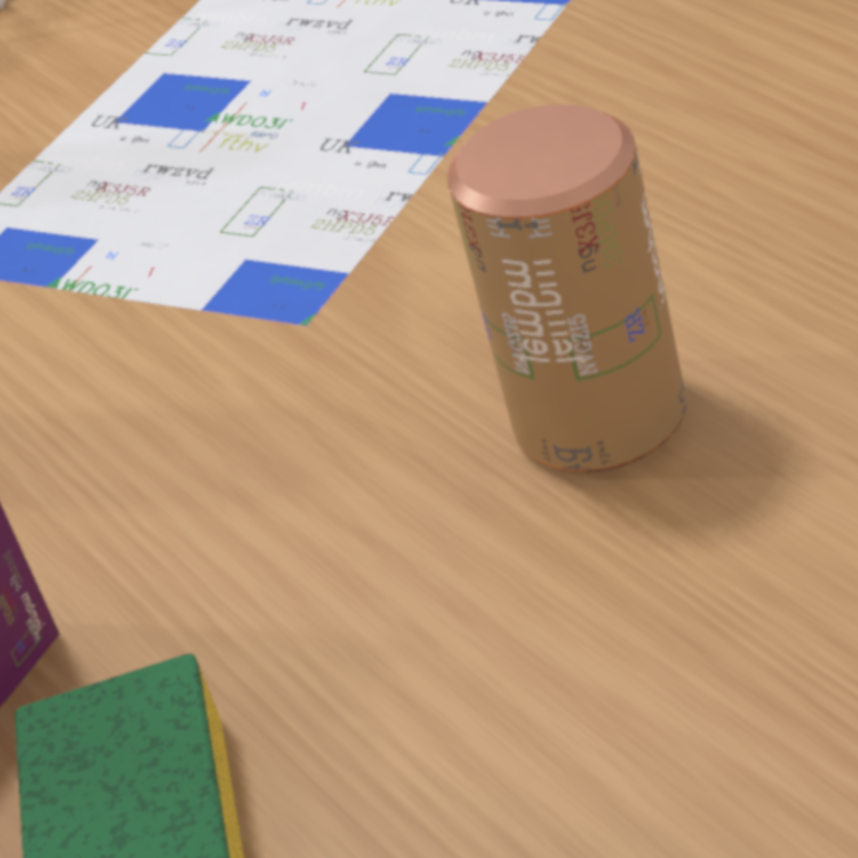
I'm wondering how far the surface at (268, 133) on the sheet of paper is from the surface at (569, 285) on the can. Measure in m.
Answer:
0.333
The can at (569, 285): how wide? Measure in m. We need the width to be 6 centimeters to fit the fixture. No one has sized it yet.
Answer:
0.064
